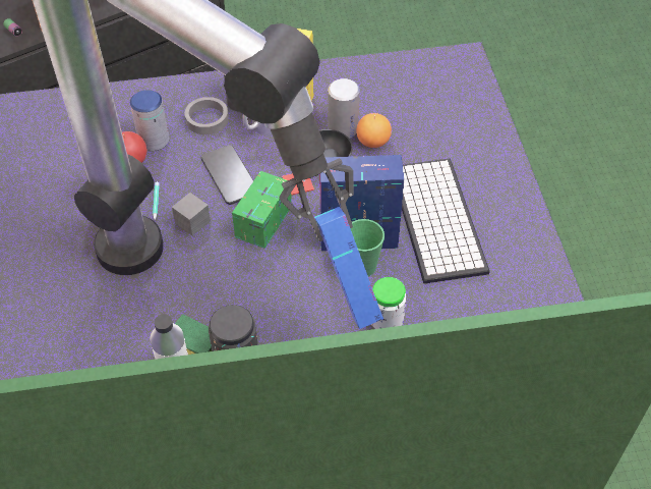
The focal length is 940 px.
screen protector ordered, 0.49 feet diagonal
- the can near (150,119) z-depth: 6 feet
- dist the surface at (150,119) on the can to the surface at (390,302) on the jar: 2 feet
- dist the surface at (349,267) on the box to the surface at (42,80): 5 feet
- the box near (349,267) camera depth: 5 feet
